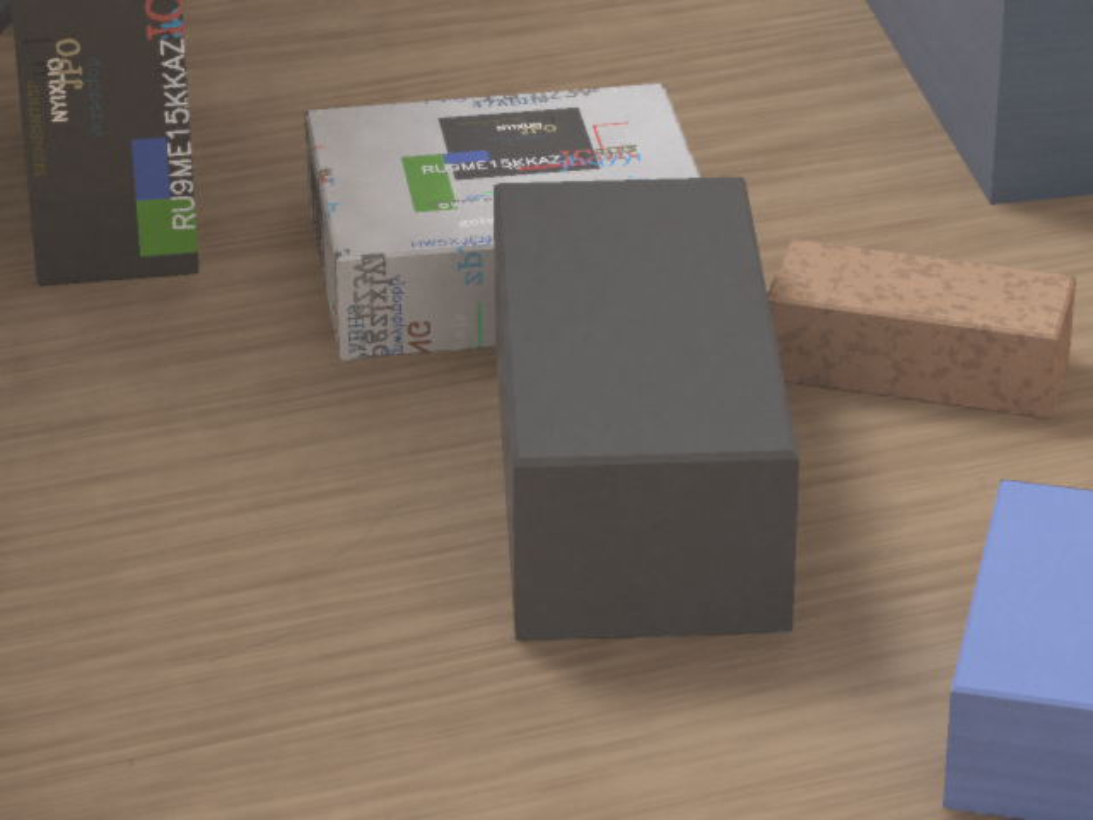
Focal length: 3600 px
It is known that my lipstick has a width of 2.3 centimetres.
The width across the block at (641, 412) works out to 5.7 centimetres.
